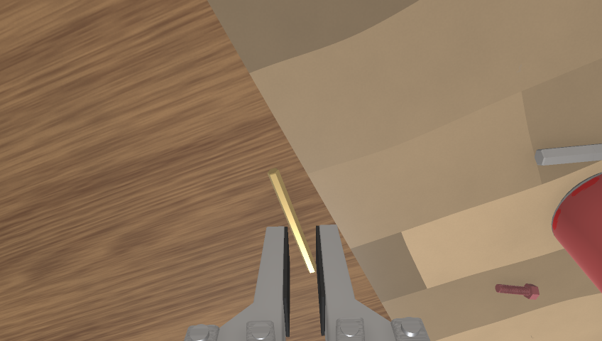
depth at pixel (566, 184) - 188 mm
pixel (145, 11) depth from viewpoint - 140 mm
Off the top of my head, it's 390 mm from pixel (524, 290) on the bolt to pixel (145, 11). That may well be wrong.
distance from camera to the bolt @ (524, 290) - 223 mm
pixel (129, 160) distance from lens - 174 mm
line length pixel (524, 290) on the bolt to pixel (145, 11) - 242 mm
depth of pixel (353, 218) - 196 mm
